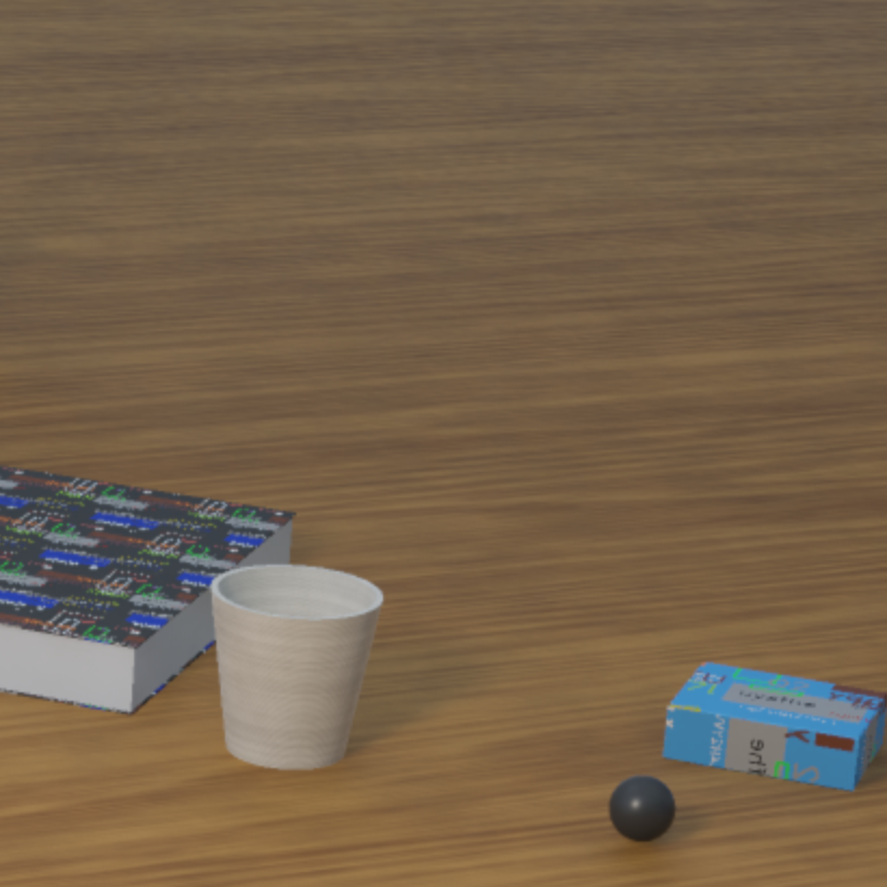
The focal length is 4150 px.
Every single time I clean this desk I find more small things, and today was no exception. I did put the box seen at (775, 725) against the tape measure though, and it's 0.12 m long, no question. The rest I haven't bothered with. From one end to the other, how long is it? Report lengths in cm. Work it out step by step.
Actual span ≈ 12.0 cm (as stated)
So the length is 12.0 cm.
